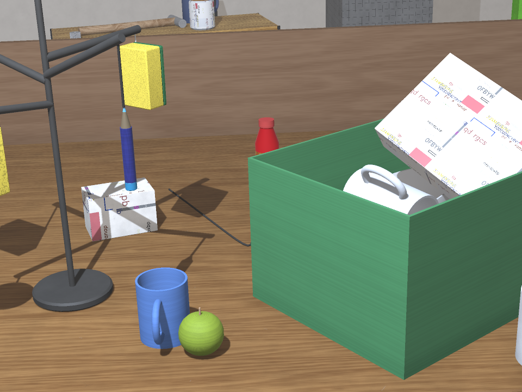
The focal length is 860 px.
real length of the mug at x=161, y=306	4.4 in
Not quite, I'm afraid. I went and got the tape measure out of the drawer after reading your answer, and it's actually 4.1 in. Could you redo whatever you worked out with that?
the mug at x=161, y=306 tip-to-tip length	4.1 in
